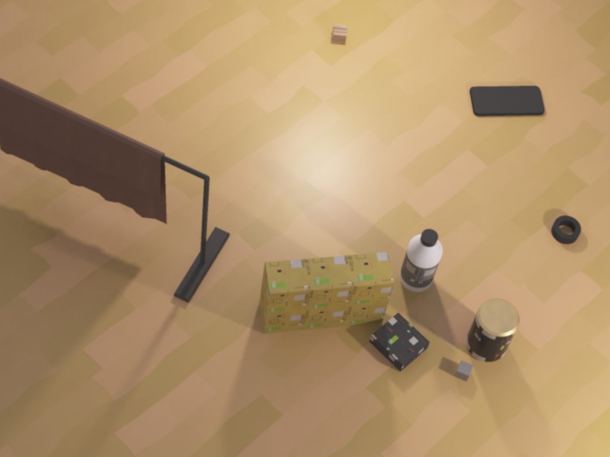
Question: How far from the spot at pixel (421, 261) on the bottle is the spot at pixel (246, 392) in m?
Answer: 0.38 m

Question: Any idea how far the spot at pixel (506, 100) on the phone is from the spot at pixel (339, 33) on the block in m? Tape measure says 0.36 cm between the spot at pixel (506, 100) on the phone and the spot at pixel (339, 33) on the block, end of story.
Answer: That 0.36 cm doesn't fit this picture. I'd estimate 0.36 m.

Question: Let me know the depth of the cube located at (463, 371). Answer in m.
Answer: 2.35 m

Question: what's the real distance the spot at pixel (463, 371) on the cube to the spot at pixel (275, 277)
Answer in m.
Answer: 0.38 m

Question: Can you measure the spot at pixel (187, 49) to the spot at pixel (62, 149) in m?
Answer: 0.48 m

